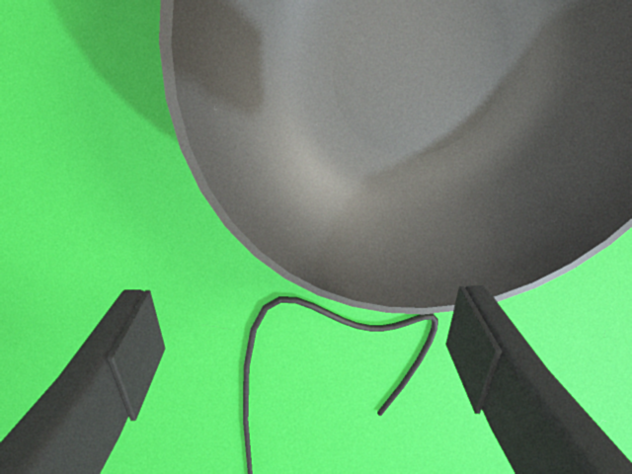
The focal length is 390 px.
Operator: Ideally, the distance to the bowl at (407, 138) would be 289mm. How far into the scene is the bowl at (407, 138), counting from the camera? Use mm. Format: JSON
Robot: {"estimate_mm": 153}
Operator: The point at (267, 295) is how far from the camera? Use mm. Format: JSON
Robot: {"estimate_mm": 195}
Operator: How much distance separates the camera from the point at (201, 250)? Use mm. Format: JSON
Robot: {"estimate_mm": 180}
